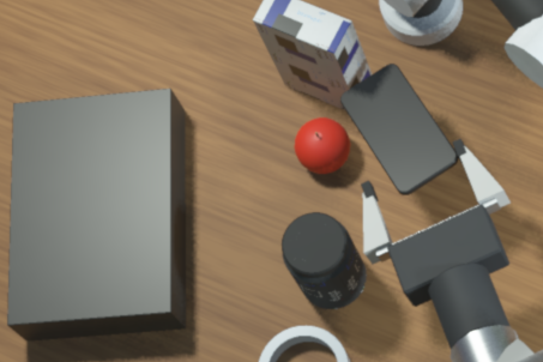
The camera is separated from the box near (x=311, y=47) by 199 cm.
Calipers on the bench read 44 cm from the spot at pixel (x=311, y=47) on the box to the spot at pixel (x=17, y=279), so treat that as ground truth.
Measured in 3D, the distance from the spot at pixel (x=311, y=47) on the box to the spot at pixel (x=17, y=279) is 44 cm.
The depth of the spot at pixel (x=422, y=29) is 229 cm.
